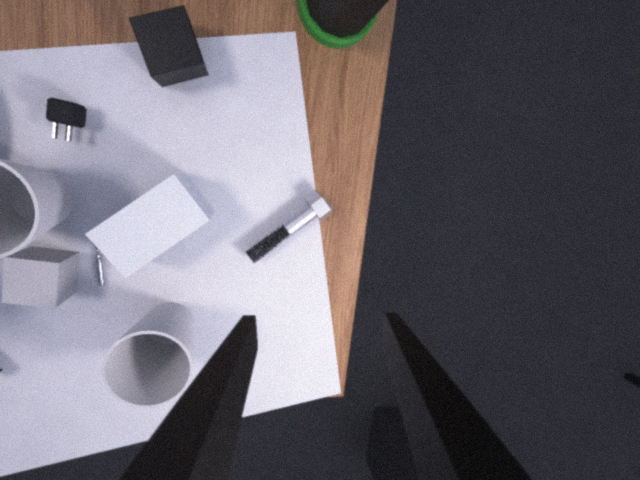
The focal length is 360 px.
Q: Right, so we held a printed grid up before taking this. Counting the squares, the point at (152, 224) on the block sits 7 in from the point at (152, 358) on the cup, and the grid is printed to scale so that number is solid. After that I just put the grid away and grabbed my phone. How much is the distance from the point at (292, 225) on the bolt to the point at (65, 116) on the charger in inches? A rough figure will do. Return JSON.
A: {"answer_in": 10}
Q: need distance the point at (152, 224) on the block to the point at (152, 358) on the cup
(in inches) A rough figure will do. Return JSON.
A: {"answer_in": 7}
